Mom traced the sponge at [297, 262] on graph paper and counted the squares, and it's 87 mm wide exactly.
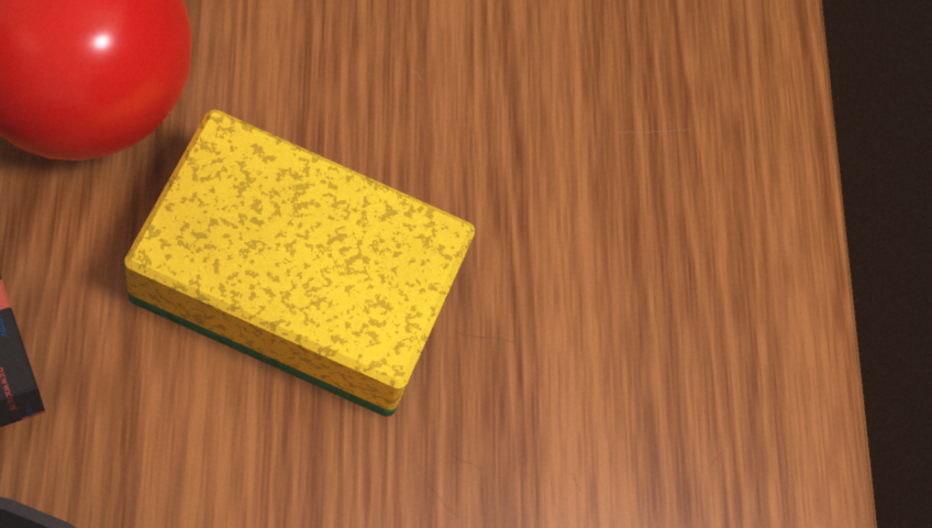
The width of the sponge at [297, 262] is 87 mm.
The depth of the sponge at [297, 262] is 440 mm.
